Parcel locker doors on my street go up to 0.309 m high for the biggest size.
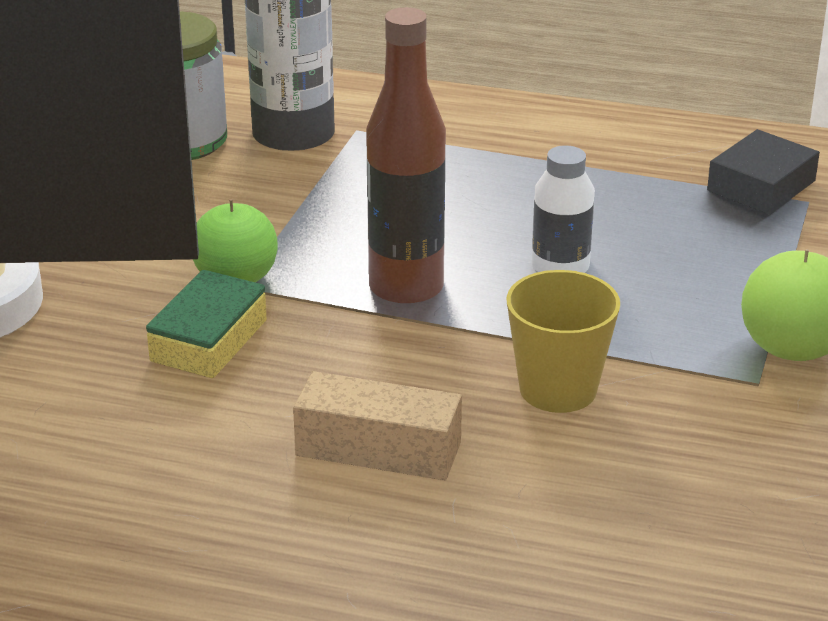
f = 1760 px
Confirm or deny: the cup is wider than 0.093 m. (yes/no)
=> no
